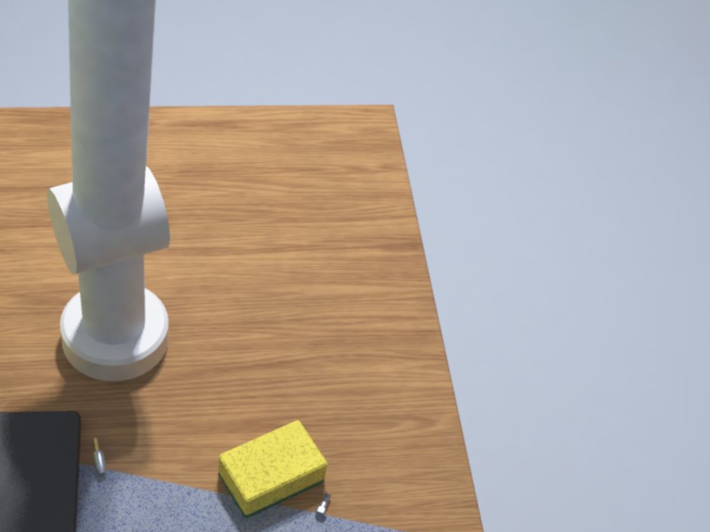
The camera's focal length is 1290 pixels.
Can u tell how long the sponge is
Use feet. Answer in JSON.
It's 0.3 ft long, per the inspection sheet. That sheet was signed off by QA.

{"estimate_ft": 0.3}

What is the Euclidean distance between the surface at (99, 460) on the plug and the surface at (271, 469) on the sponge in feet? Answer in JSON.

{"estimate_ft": 0.5}

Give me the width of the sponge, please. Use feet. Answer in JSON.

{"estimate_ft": 0.2}

